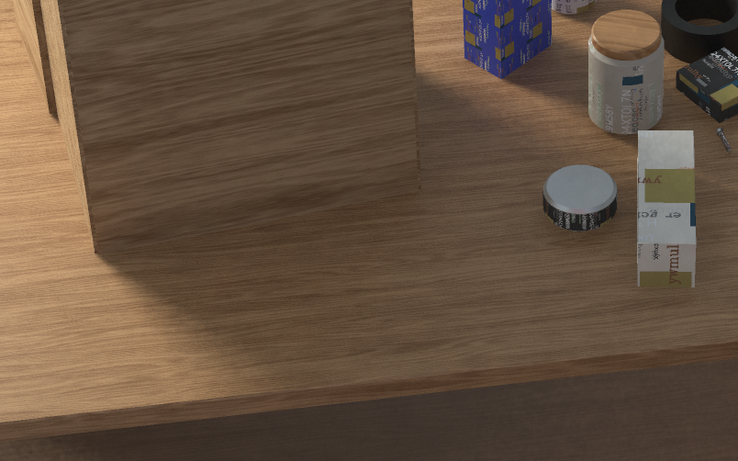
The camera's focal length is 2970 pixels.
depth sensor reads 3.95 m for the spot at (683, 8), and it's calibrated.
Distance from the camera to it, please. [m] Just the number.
3.95
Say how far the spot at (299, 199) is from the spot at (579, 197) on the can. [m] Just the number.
0.35
